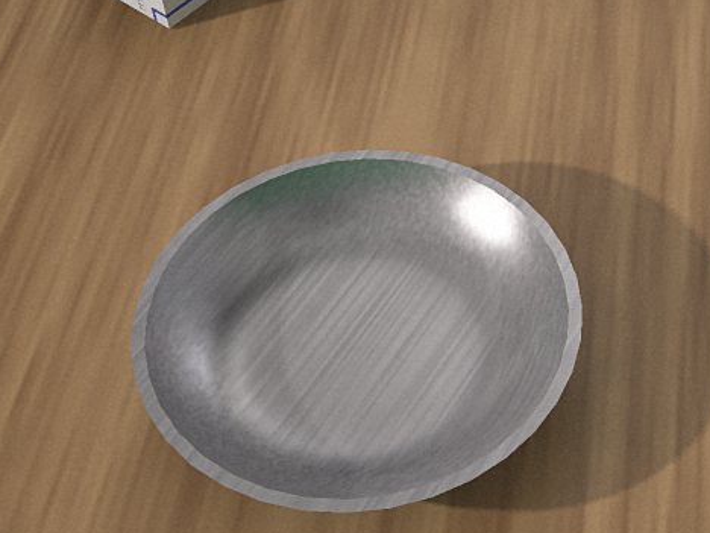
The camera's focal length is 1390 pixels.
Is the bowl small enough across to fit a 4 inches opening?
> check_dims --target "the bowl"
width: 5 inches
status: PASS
no
